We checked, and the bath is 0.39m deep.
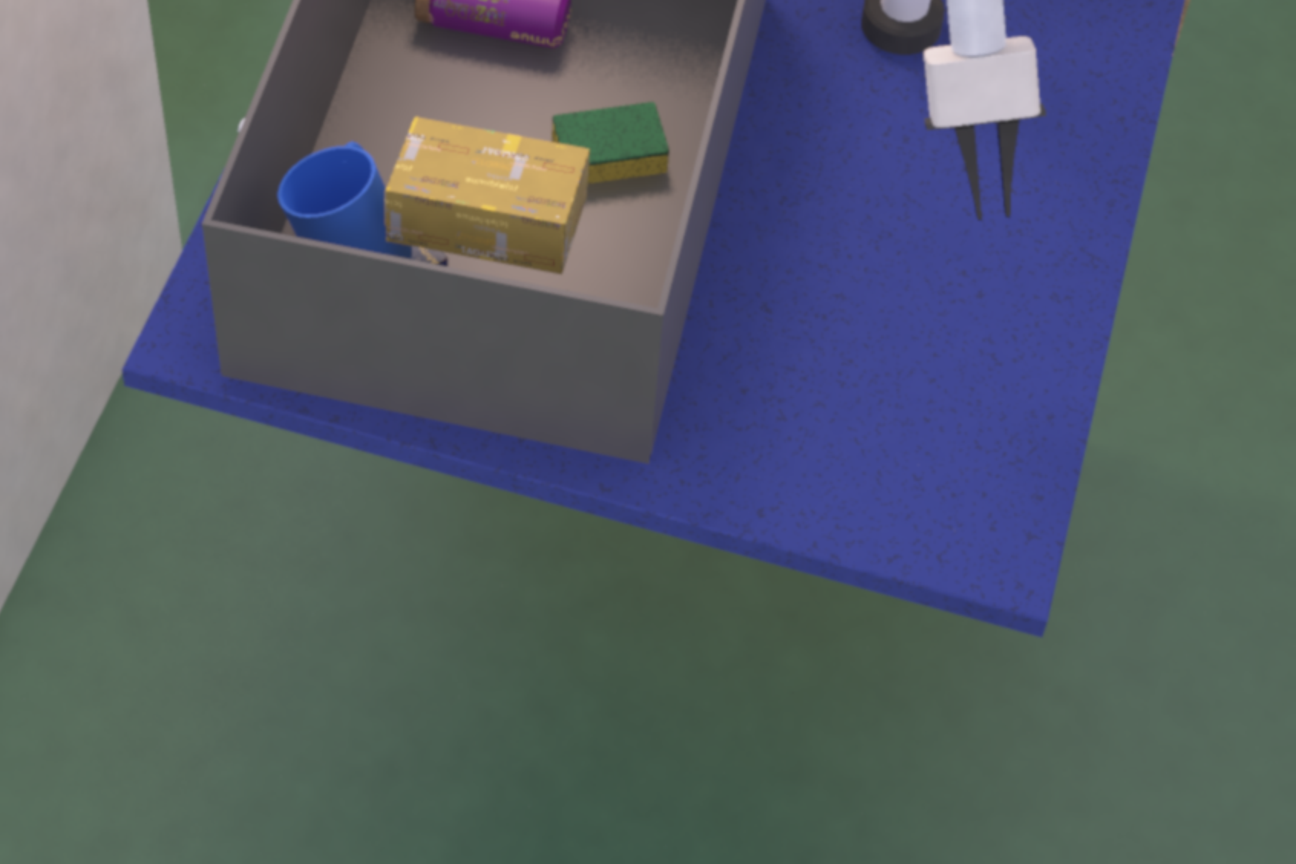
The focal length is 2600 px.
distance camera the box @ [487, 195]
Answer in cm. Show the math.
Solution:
Physical span: about 16.8 cm
Edges: (391, 176), (581, 213)
Span in pixels = sqrt((581 - 391)^2 + (213 - 176)^2) = 194 px
Distance = focal length * physical span / span in pixels = 2600 * 16.8 / 194 = 225.2 cm
